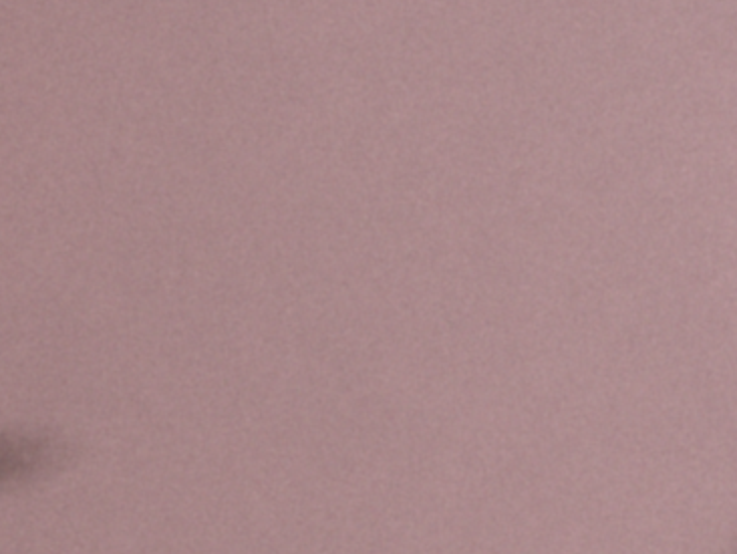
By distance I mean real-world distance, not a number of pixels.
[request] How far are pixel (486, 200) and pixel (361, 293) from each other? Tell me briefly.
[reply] Looks like 2 cm.
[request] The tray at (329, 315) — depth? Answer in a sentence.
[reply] It's about 14 cm away.
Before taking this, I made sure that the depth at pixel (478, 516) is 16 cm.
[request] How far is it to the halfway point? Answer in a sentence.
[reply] That would be 8 cm.
